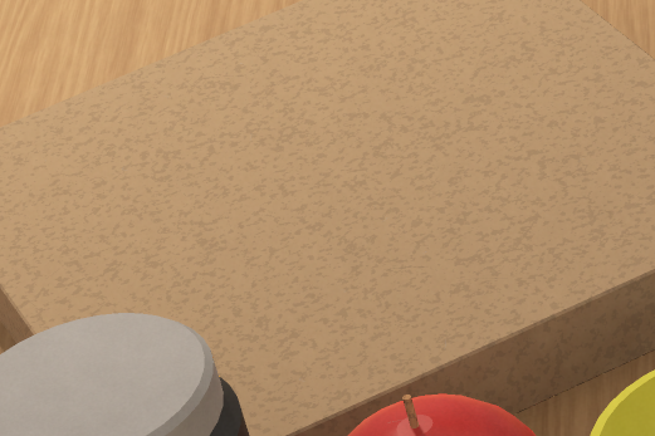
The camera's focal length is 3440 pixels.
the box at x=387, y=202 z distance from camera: 1156 mm
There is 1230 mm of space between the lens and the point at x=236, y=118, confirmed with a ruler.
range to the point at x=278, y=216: 1166 mm
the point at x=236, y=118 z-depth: 1230 mm
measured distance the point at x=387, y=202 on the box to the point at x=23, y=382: 229 mm
